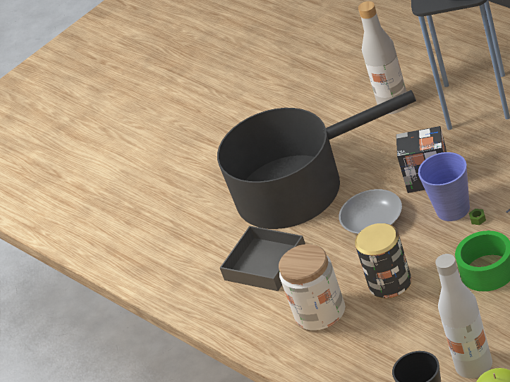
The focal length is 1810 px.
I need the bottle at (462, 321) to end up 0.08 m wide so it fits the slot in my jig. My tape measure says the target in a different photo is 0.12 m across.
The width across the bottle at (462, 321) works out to 0.06 m.
